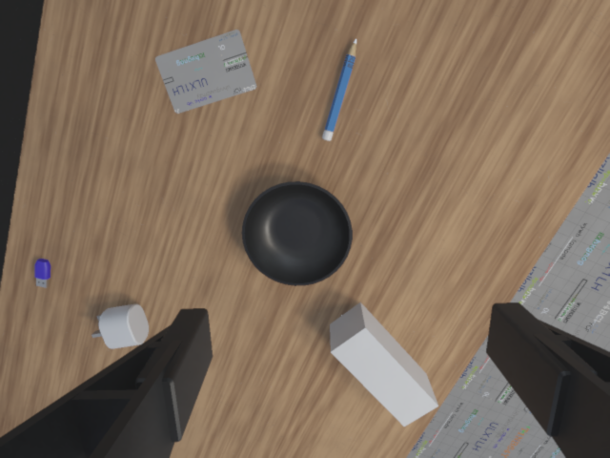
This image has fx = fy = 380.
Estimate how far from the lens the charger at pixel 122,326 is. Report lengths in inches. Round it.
17 inches.

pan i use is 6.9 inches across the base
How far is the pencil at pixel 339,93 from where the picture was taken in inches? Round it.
14 inches.

